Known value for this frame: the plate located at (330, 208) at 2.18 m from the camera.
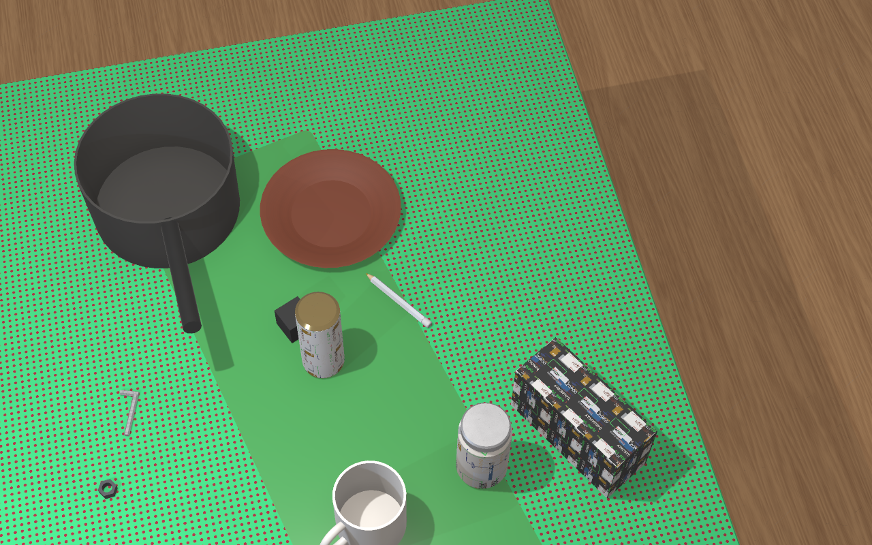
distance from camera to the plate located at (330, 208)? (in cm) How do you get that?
Distance ≈ 218.0 cm (given)
So the depth is 218.0 cm.
